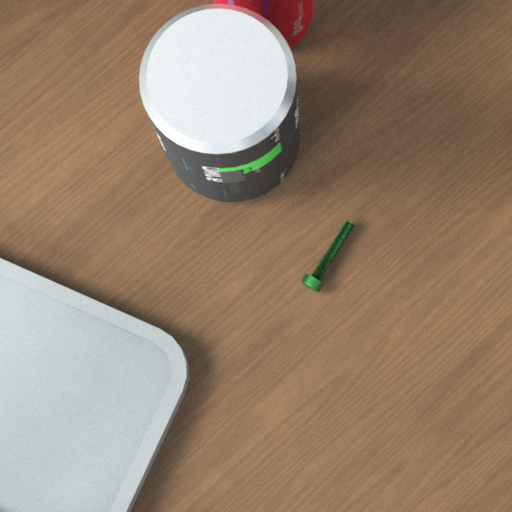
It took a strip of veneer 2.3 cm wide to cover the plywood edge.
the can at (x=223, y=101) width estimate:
7.1 cm
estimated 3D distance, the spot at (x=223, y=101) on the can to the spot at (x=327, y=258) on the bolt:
12.6 cm
